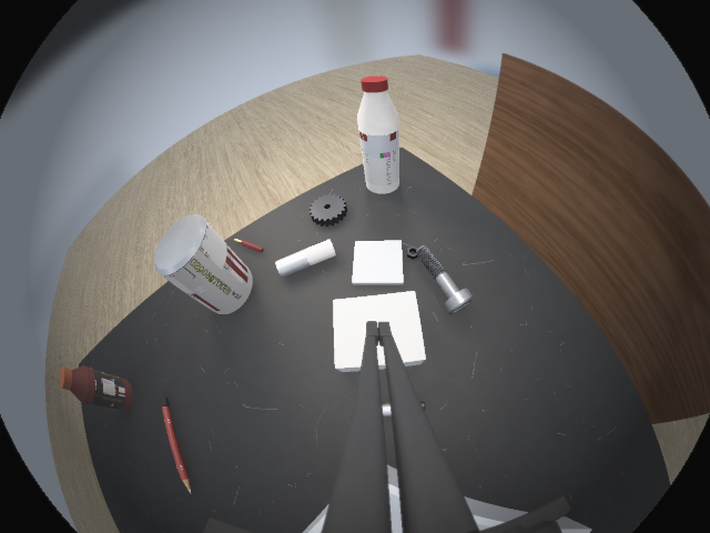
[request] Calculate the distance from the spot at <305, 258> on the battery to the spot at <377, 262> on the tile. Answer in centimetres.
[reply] Approx. 8.2 cm
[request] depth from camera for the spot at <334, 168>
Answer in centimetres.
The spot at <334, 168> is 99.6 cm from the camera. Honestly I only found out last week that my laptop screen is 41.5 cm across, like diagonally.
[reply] 99.6 cm
